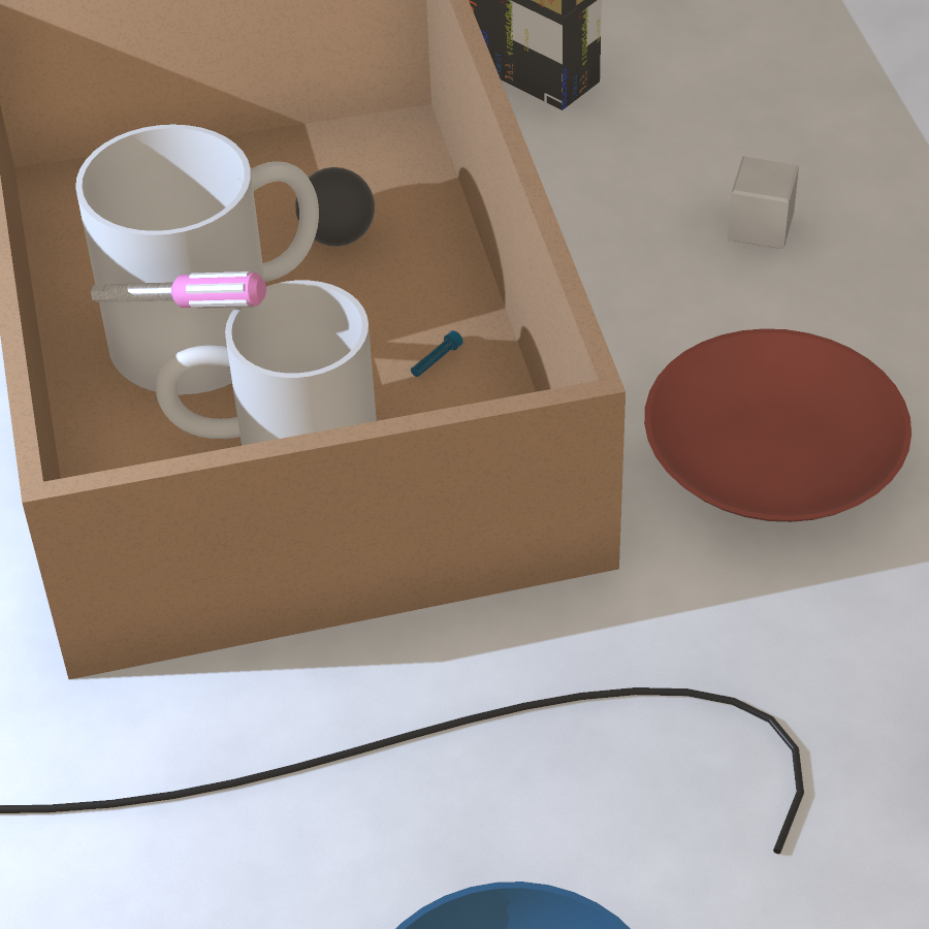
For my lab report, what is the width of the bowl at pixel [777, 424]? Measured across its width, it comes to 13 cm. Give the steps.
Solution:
True span ≈ 13.0 cm, as given
There's nothing to calculate: the width is 13.0 cm.
